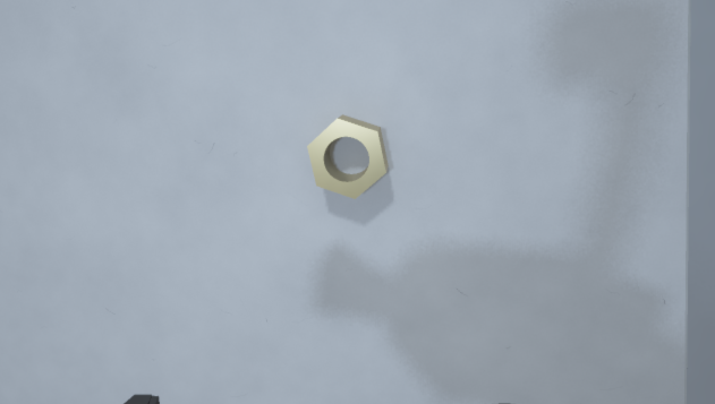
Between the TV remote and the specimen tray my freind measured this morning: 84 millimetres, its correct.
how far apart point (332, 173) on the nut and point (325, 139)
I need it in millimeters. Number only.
20
